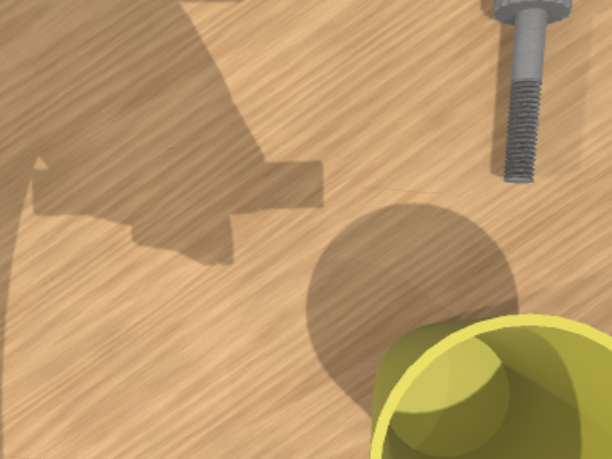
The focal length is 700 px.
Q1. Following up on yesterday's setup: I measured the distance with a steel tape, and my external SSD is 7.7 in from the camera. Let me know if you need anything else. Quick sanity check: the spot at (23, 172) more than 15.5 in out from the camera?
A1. No.

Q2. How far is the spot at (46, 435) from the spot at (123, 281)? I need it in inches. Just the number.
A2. 2.8

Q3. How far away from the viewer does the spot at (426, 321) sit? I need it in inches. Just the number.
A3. 11.3

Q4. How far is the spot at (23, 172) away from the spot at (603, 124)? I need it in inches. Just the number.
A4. 9.4

